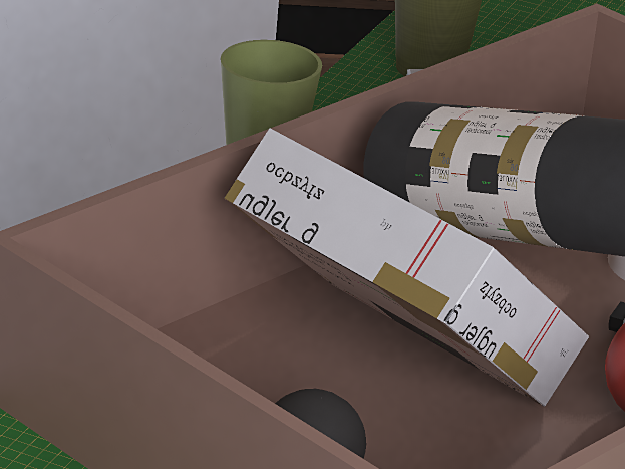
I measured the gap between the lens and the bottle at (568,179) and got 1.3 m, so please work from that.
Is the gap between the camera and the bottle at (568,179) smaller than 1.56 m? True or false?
True.
